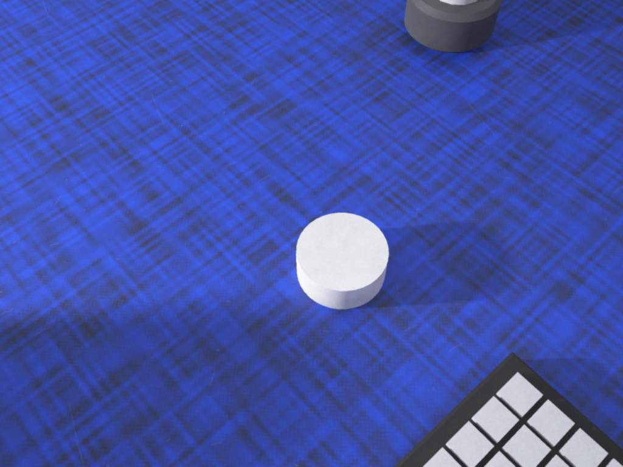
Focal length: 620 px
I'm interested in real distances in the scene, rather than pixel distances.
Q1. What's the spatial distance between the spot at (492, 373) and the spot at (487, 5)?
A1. Roughly 10.9 in in a straight line.

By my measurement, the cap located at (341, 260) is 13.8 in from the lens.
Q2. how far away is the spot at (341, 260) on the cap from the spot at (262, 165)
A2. 4.1 in

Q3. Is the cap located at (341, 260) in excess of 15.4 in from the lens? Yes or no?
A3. No.

